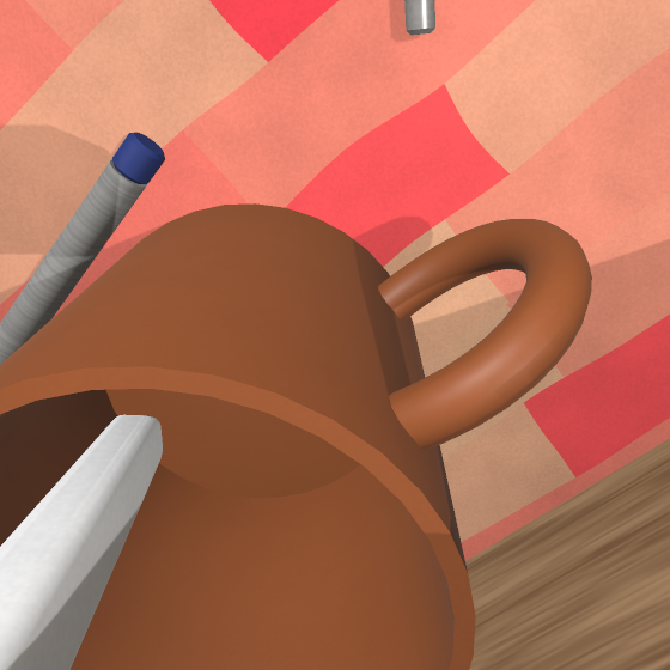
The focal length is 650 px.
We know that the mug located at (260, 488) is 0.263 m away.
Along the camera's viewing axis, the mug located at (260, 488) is 0.263 m out.
